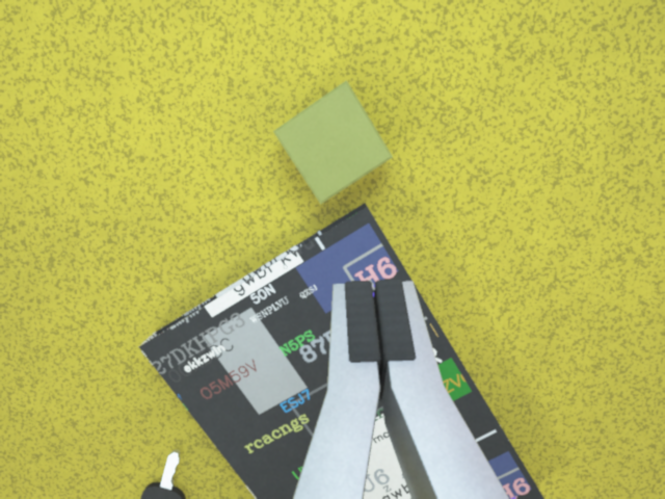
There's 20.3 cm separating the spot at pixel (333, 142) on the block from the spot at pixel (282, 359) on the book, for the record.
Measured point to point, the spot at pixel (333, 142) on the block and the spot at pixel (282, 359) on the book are 20.3 cm apart.
